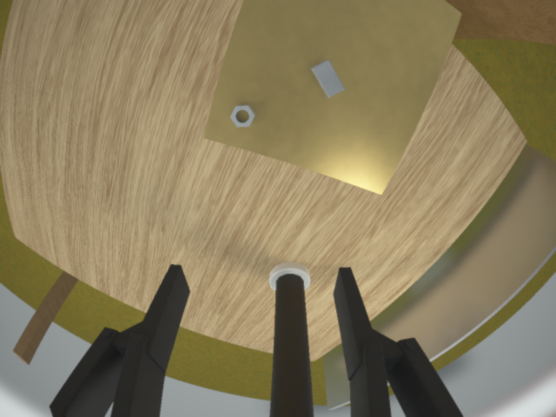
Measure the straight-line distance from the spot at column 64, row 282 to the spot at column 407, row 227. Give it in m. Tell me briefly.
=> Close to 1.613 metres.
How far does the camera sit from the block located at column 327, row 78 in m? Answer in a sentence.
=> I'd estimate 0.313 metres.
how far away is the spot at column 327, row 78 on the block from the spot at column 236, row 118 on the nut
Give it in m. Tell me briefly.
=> Estimated: 0.145 metres.
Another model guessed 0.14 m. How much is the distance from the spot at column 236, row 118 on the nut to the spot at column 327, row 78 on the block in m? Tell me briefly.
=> Around 0.145 metres.
